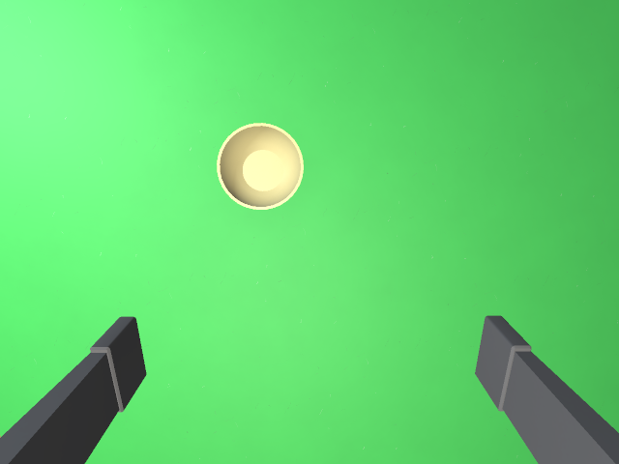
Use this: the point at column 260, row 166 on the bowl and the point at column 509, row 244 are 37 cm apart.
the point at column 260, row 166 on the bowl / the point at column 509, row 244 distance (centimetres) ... 37
